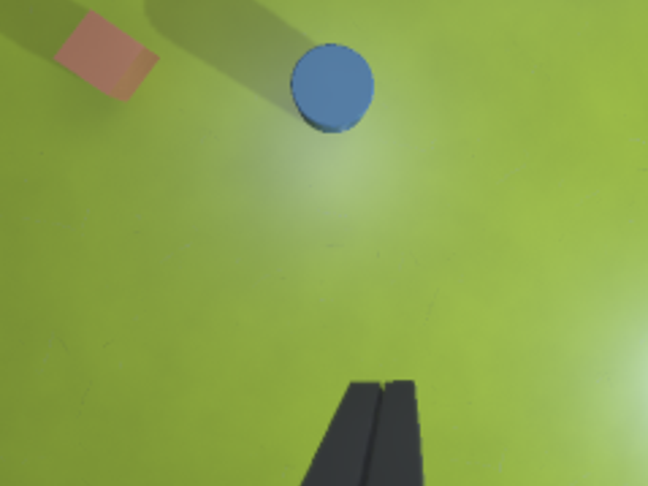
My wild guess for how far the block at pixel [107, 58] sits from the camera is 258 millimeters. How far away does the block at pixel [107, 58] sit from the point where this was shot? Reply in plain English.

Relative to the camera, the block at pixel [107, 58] sits at a depth of 323 millimeters.

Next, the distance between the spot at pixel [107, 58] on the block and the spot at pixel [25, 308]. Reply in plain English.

The segment joining the spot at pixel [107, 58] on the block and the spot at pixel [25, 308] has a length of 141 millimeters.

